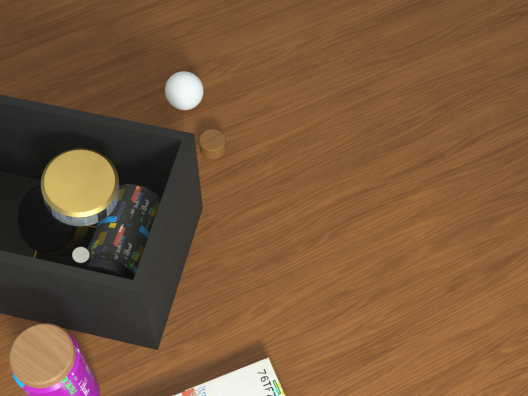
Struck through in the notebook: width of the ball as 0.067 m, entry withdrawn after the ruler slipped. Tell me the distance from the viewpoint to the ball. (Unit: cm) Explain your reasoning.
Actual span: about 5.2 cm
Endpoints: (165, 90), (203, 90)
Span in pixels = 203 - 165 = 38 px
Focal length: about 810 px
Depth = focal length * actual span / span in pixels = 810 * 5.2 / 38 = 110.8 cm
